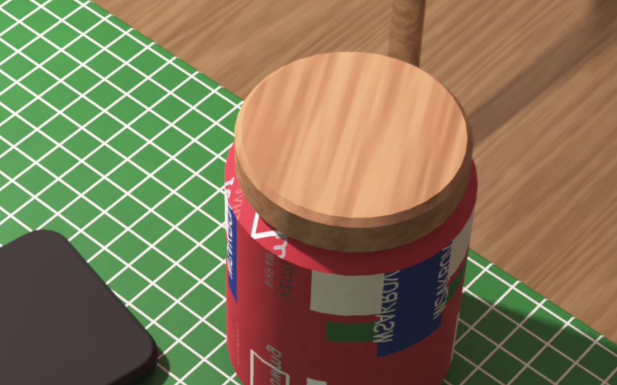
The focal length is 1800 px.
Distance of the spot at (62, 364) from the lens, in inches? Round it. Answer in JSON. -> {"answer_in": 23}
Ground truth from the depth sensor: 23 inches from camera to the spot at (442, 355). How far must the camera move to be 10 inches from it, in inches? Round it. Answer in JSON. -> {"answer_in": 13}
